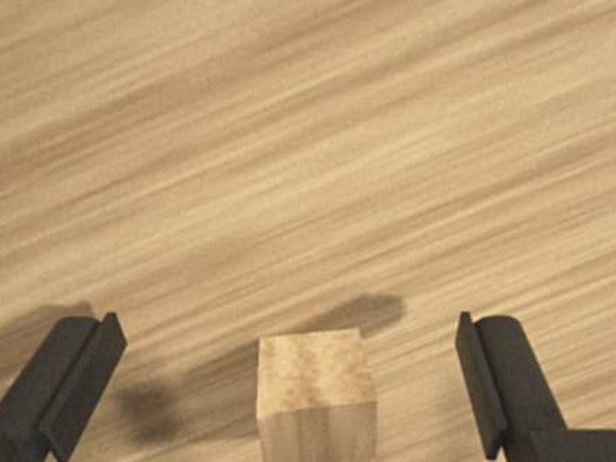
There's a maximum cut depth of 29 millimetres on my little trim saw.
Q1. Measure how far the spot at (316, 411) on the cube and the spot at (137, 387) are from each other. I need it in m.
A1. approx. 0.06 m

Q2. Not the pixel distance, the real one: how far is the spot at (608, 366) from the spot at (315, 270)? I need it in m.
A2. approx. 0.11 m

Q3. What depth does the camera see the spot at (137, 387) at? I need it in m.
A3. approx. 0.14 m

